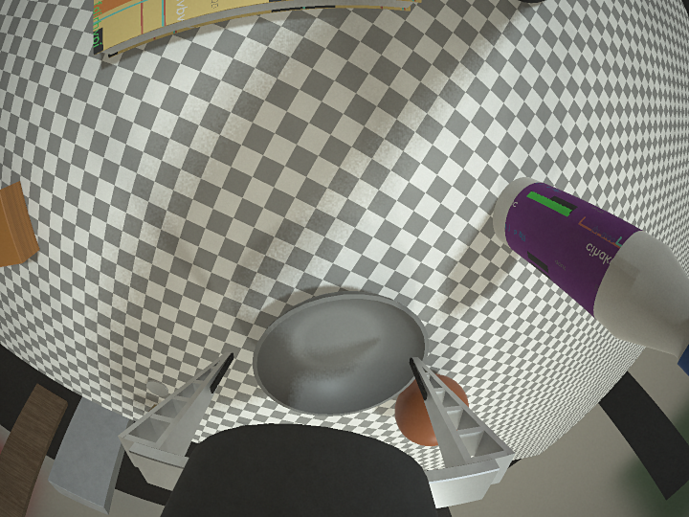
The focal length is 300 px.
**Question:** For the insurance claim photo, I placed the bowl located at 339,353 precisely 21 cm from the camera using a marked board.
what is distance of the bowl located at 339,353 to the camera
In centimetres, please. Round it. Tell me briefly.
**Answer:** The depth is 21 cm.

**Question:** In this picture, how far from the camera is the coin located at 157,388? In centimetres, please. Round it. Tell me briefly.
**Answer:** It's 21 cm away.

